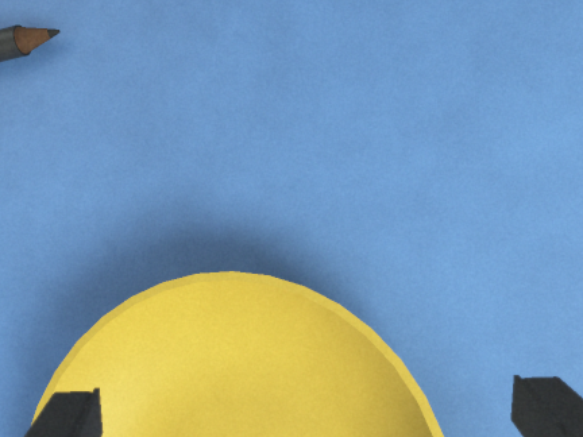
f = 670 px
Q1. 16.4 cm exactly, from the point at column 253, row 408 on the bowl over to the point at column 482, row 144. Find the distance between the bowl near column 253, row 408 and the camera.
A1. 31.5 cm from the camera.

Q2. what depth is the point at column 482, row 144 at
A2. It's 31.7 cm away.

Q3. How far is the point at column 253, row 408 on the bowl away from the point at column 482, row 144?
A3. I'll go with the given 16.4 cm.

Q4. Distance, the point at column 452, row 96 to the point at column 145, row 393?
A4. Straight line: 20.7 cm.

